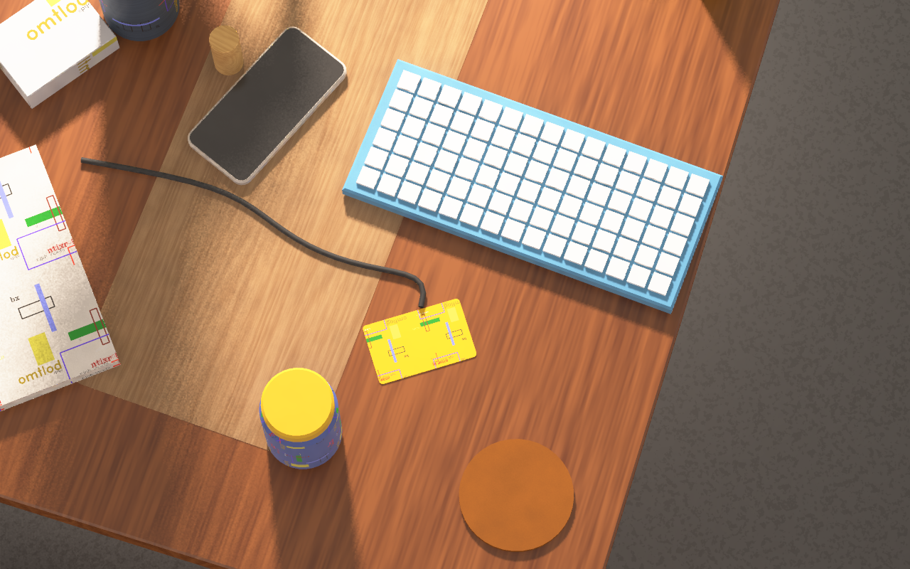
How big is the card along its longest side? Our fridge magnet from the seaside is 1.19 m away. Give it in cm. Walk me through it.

Distance from the camera ≈ 236.7 cm
Endpoints: (371, 355), (467, 327)
Apparent size = √((467 - 371)² + (355 - 327)²) = 100 px
Focal length ≈ 2790 px
Real size = distance from the camera × apparent size / focal length = 236.7 × 100 / 2790 = 8.5 cm
